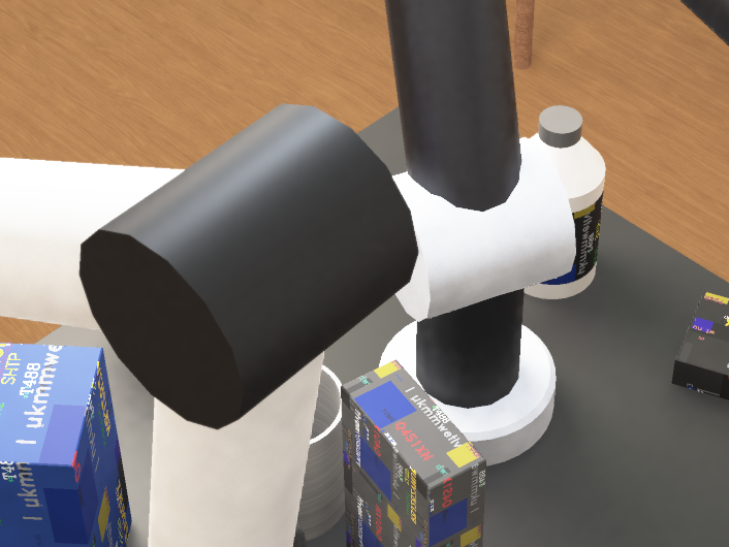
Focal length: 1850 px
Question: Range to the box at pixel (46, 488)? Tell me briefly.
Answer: 41 in.

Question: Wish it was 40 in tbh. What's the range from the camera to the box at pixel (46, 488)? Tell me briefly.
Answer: Estimated at 41 in.

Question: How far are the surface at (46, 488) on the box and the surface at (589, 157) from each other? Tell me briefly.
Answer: Just about 18 in.

